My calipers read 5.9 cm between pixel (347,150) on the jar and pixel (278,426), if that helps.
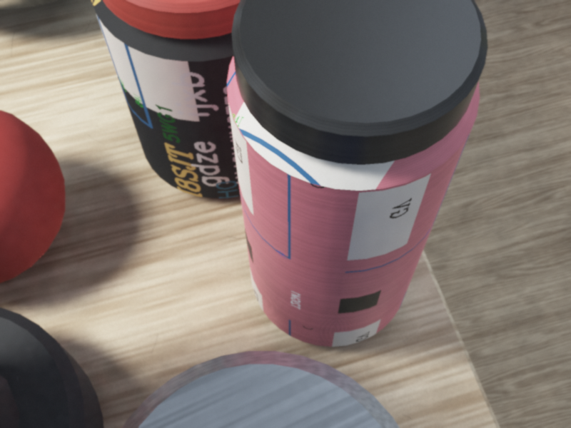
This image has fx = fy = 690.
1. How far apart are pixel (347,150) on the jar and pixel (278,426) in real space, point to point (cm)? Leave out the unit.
5.9
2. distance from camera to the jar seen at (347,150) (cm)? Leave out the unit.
14.8
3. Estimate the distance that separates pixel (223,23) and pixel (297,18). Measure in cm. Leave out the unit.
5.8
